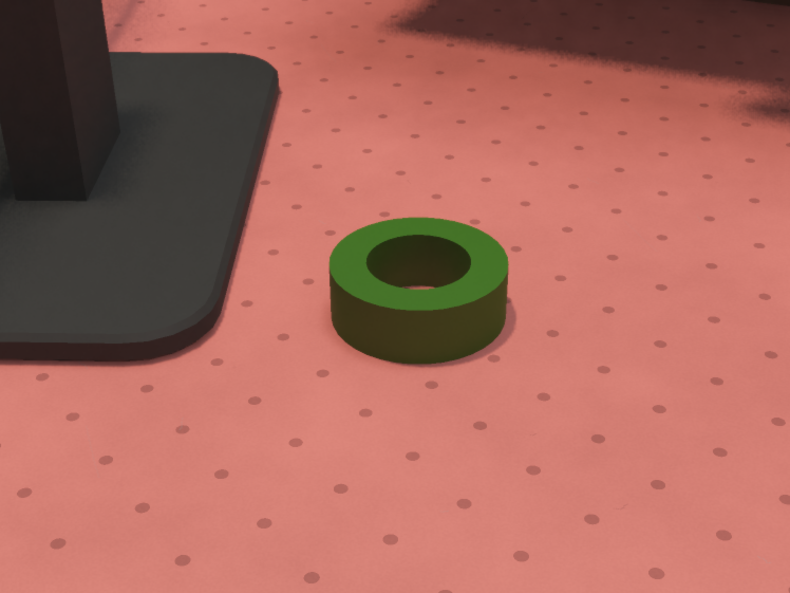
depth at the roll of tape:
36 cm
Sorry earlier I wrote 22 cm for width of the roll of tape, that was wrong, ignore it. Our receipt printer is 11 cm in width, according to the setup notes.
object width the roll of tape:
5 cm
